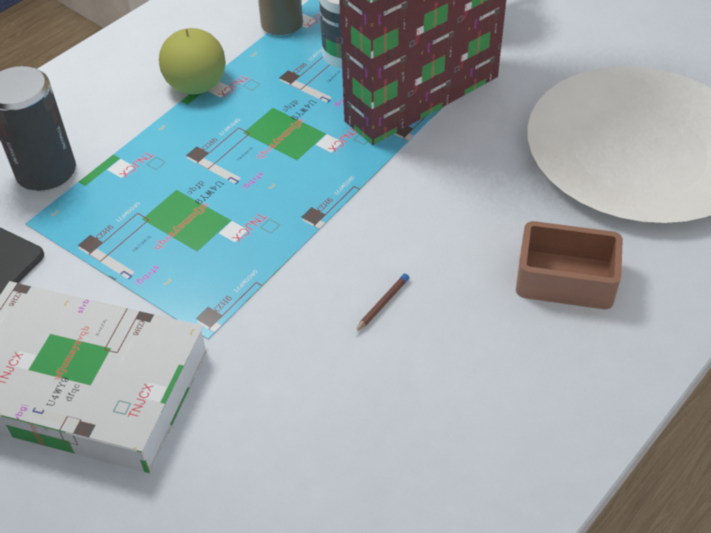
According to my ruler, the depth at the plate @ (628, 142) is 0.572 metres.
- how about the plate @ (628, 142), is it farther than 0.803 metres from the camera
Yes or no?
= no
